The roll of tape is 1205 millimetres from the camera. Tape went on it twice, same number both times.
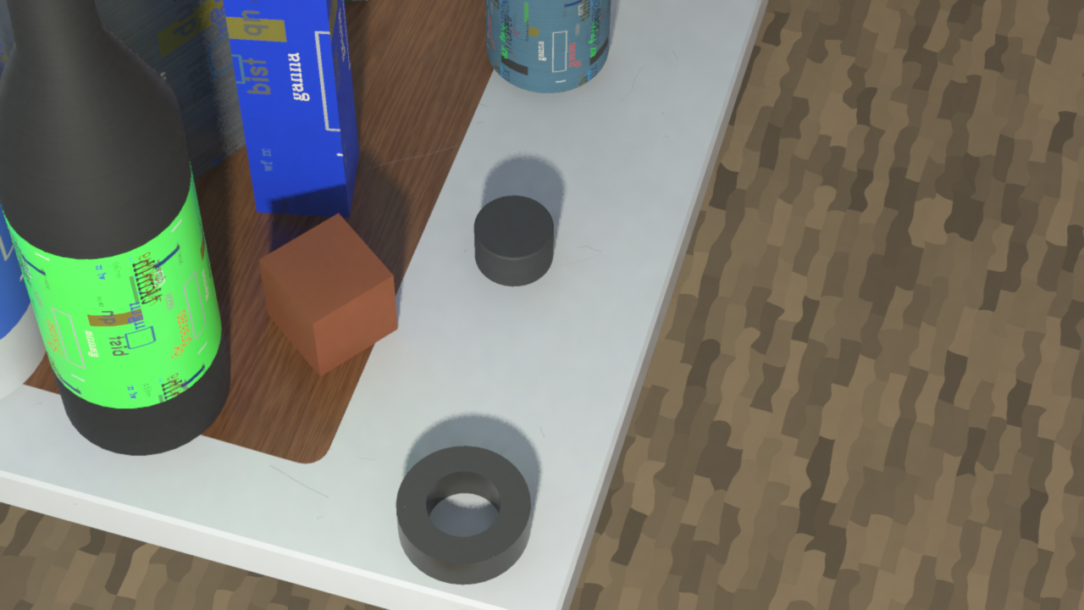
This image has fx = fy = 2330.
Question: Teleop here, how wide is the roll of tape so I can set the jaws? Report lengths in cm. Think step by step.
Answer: Depth = 120.5 cm (from the question)
Edge pixels: (396, 515), (530, 515)
Span in pixels = 530 - 396 = 134 px
Real span = depth * span in pixels / focal length = 120.5 * 134 / 2330 = 6.9 cm
